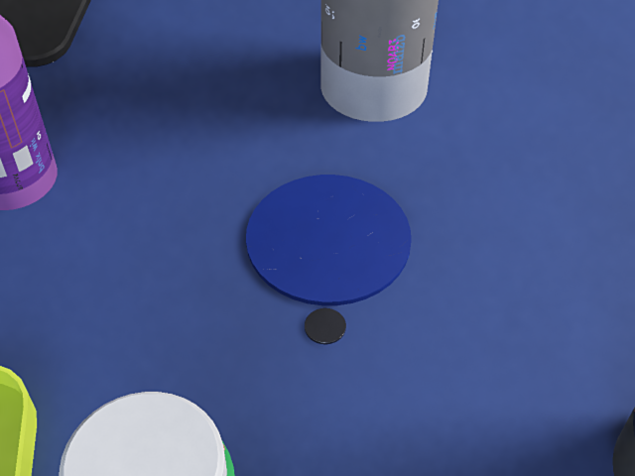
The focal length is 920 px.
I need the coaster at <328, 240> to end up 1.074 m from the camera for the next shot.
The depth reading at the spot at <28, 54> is 0.663 m.
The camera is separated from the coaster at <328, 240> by 0.561 m.
